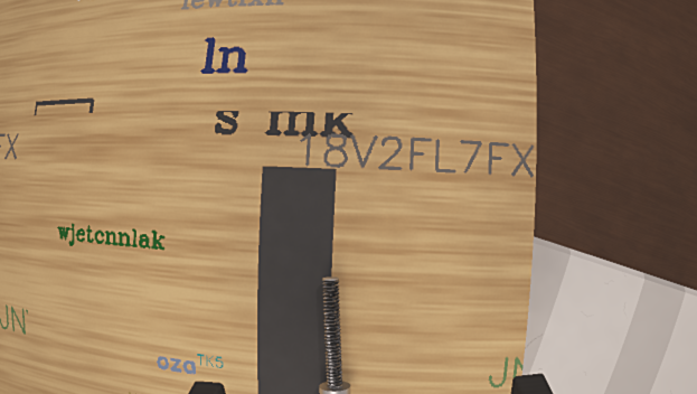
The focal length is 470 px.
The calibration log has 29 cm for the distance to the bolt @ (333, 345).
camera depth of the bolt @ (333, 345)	29 cm
